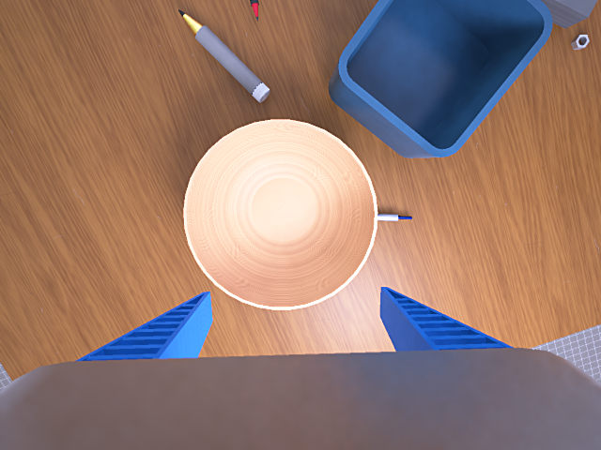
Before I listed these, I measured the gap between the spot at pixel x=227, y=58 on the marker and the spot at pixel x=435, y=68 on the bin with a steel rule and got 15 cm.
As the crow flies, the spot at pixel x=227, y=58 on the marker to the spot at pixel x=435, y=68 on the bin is 15 cm.
